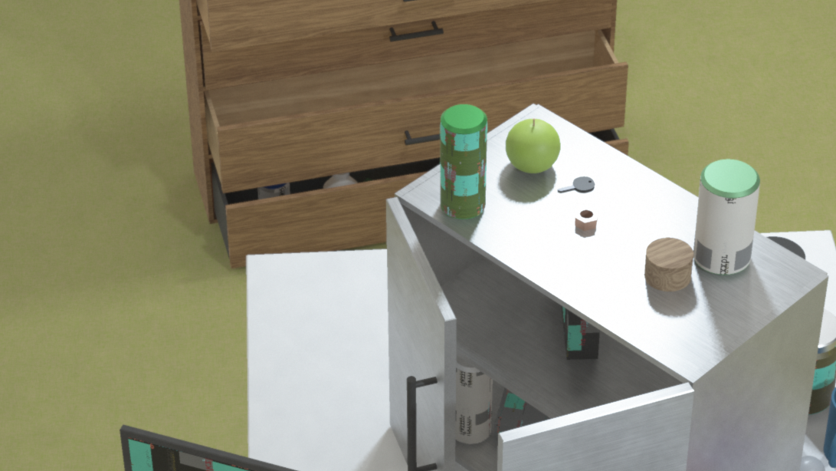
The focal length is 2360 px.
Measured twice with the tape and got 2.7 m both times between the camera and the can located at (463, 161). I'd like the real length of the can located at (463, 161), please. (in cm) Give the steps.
Distance ≈ 270.0 cm (from the question)
Edges: (463, 219), (464, 104)
Size in the image = √((464 − 463)² + (219 − 104)²) = 115 px
Actual size = distance × size in the image / focal length = 270.0 × 115 / 2360 = 13.2 cm
